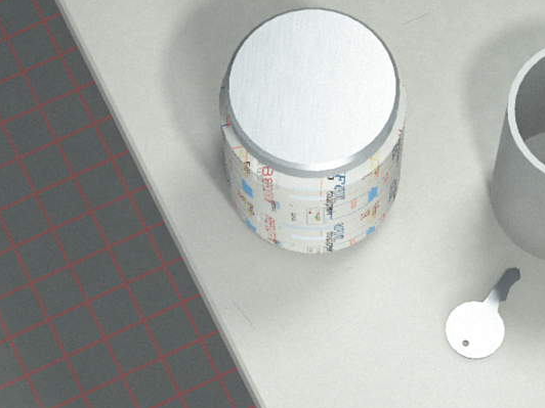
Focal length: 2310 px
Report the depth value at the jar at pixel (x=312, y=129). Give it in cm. ~99.5 centimeters.
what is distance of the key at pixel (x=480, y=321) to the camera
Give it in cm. ~108.3 centimeters.
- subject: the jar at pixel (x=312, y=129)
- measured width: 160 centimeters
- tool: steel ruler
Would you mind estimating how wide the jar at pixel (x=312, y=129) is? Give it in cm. I think there's been a mix-up: it looks like 8 centimeters, not 160 centimeters.
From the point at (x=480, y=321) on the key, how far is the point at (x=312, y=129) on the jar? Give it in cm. ~14.8 centimeters.
